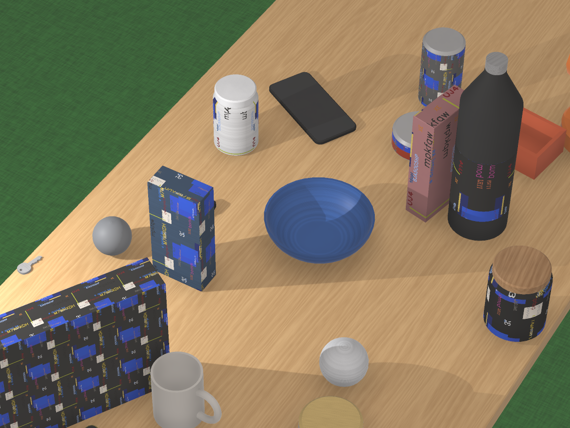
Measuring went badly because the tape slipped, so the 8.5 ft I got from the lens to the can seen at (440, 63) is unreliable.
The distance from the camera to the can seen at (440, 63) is 9 ft.
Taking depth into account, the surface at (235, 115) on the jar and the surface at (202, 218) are 0.9 ft apart.
